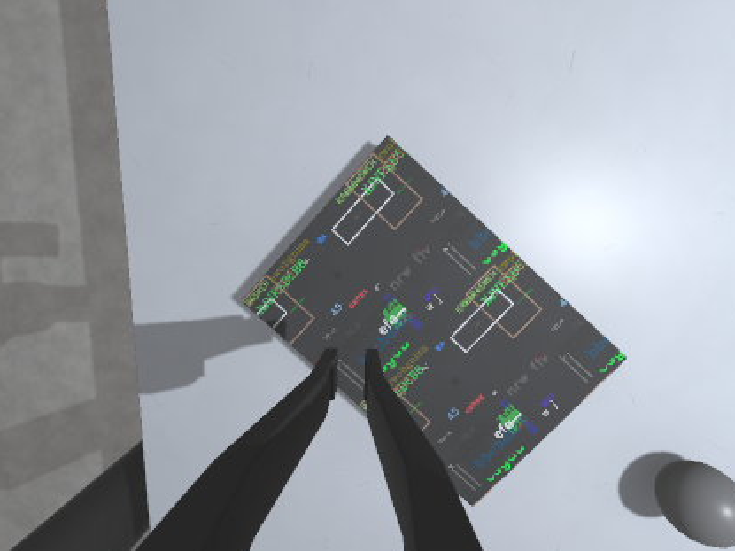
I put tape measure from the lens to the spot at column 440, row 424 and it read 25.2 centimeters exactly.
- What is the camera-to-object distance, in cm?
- 25.2 centimeters
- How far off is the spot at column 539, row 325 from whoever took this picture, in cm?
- approximately 23.9 centimeters
